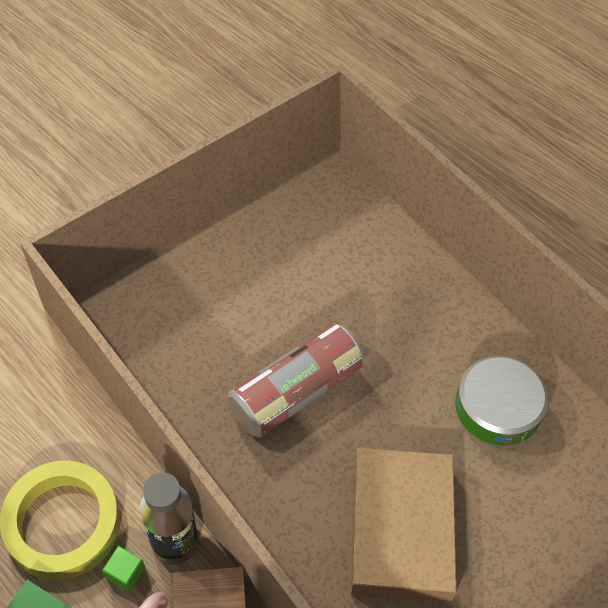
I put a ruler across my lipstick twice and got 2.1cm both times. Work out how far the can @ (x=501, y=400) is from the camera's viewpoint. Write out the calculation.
Real span ≈ 8.4 cm
Opposite edges: (460, 380), (541, 421)
Apparent span = √((541 - 460)² + (421 - 380)²) = 91 px
Focal length ≈ 980 px
Distance = focal length · real span / apparent span = 980 · 8.4 / 91 = 90.5 cm
